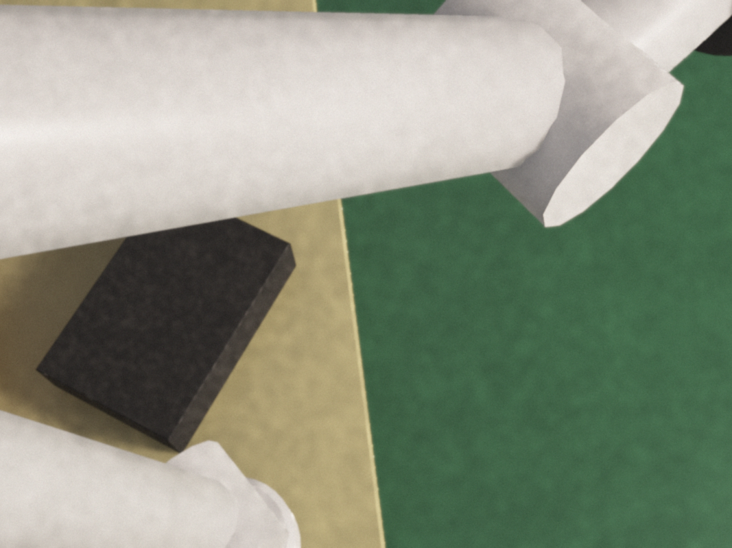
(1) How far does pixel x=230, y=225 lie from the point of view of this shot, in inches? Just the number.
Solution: 24.1
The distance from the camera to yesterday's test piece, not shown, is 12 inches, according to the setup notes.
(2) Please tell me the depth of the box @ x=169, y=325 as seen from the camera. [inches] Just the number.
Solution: 23.1
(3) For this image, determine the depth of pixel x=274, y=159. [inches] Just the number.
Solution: 7.3
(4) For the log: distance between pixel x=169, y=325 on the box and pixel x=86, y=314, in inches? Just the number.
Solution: 2
